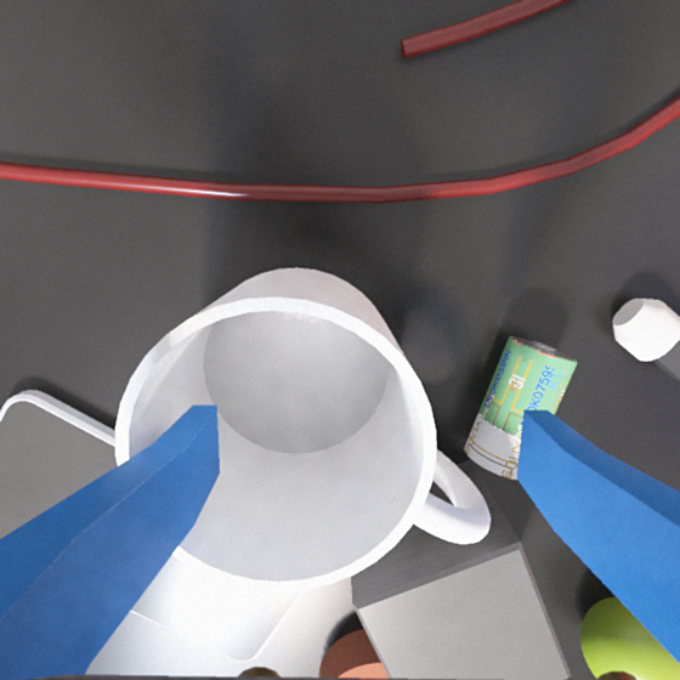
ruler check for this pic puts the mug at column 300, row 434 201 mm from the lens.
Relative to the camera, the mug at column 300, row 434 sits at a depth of 201 mm.
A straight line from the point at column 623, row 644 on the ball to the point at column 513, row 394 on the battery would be 118 mm long.
